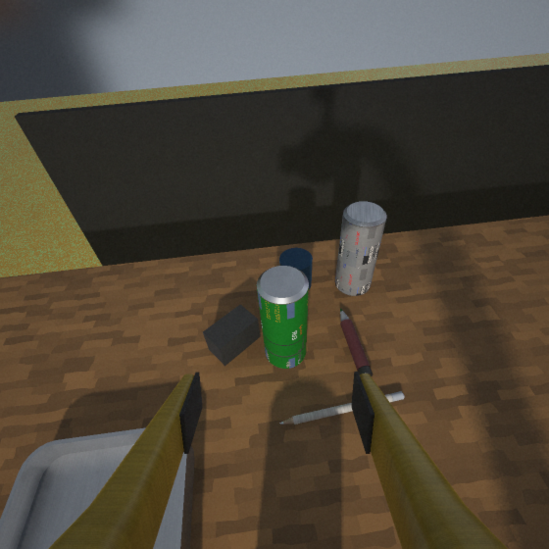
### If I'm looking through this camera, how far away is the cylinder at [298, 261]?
About 46.4 centimetres

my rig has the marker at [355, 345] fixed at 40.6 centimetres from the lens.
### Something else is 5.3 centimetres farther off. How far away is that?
45.9 centimetres

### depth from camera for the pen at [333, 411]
About 35.8 centimetres

